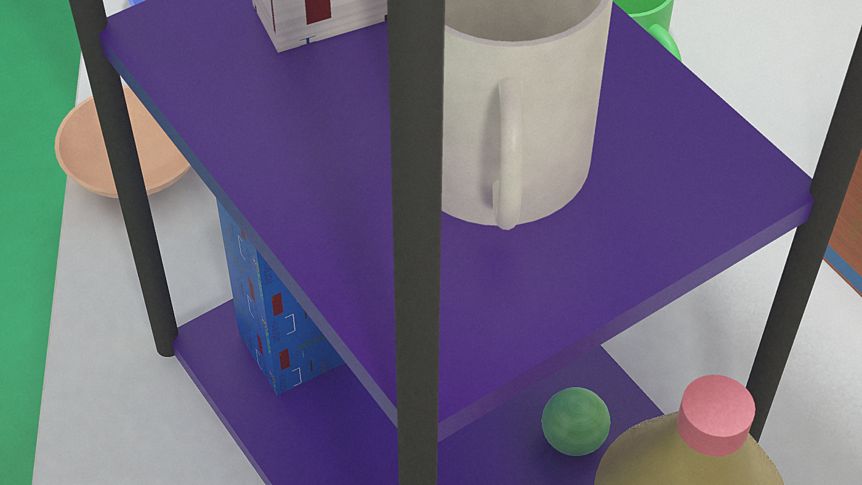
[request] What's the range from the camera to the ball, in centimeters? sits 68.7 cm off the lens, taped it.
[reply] 68.7 cm.
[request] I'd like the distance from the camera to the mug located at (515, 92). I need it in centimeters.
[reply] Around 45.6 cm.
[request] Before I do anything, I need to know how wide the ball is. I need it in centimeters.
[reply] Around 3.2 cm.
